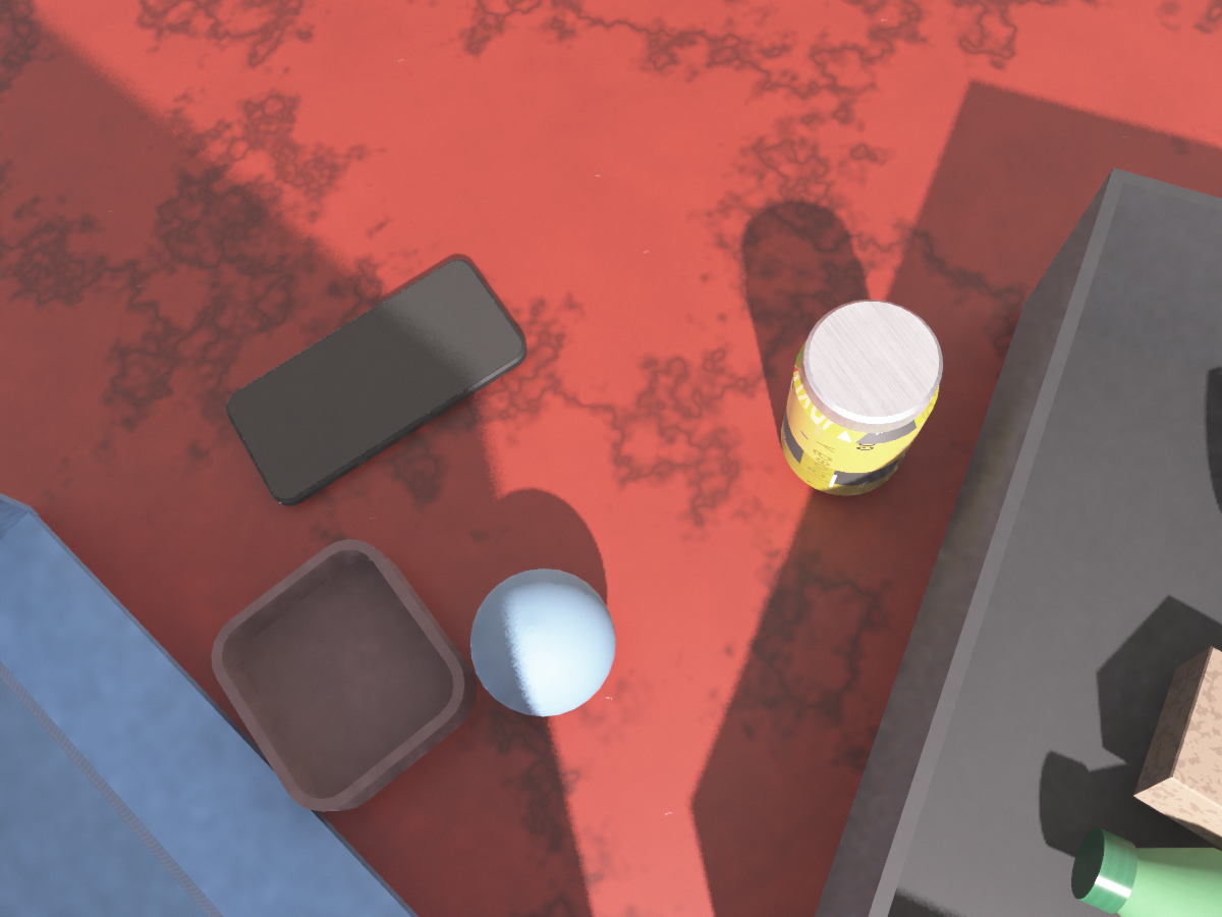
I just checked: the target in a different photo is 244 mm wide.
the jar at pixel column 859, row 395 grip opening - 61 mm
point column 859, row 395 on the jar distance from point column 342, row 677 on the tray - 283 mm
